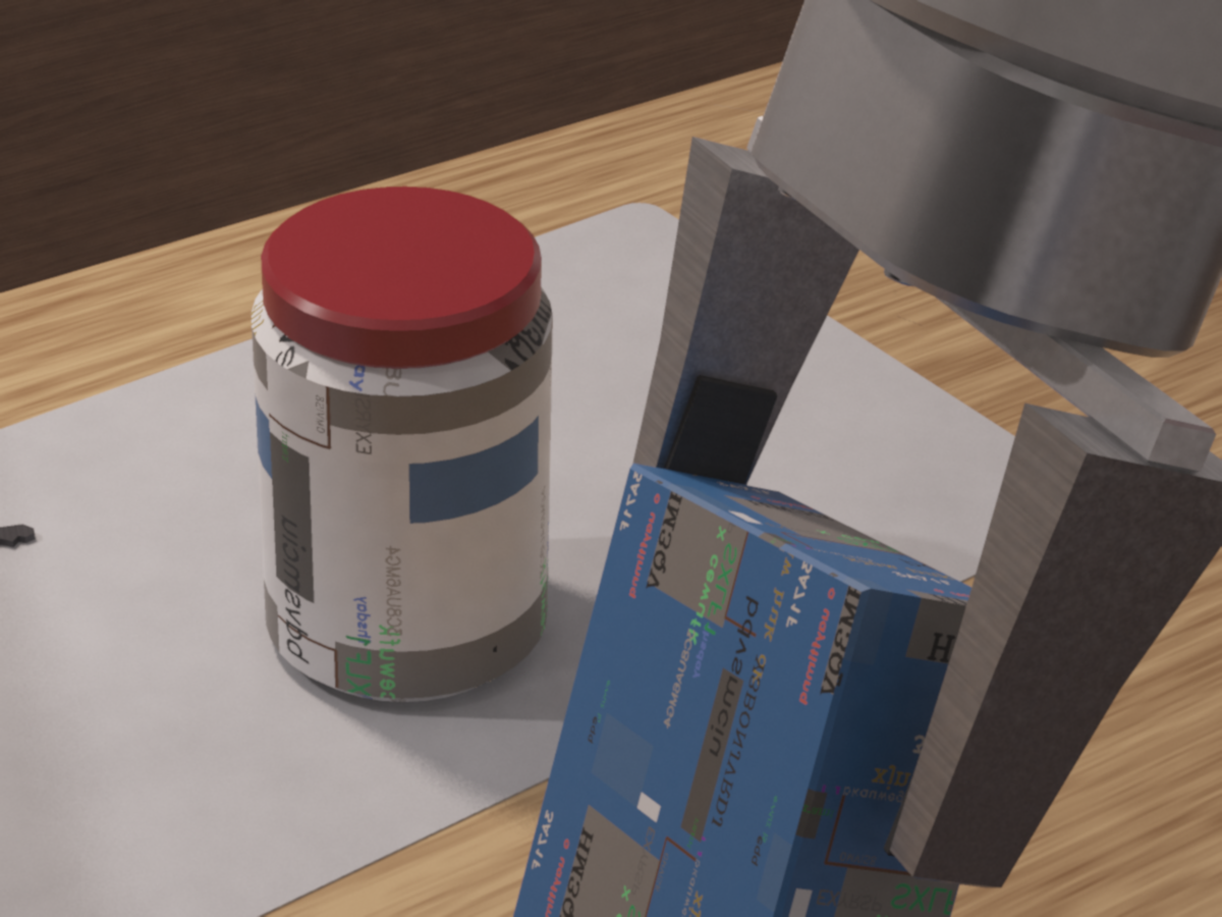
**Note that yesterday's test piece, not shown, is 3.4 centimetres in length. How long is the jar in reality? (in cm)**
About 14.3 centimetres.

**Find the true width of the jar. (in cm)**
About 8 centimetres.

